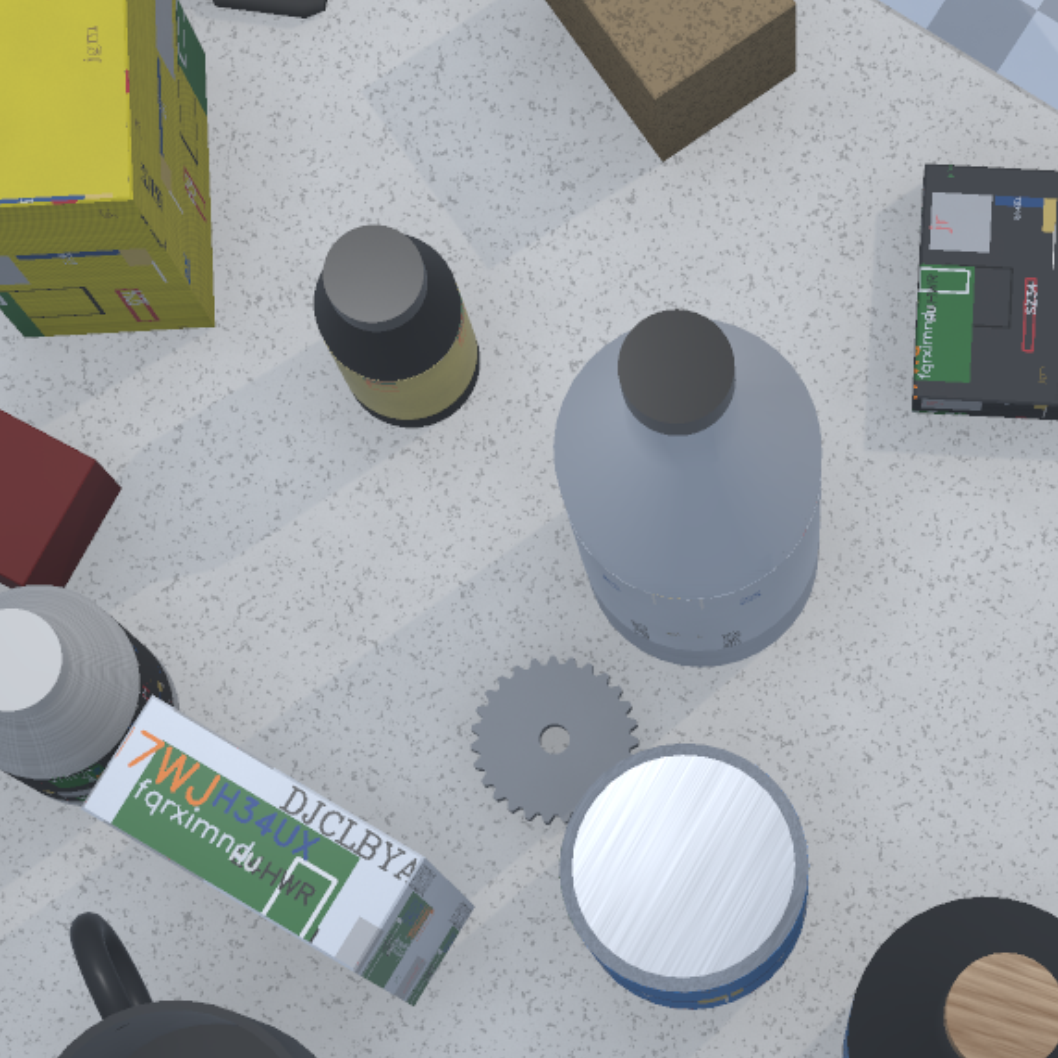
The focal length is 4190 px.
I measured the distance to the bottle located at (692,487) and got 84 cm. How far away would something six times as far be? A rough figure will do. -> 504 cm
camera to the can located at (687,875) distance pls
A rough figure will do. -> about 91 cm
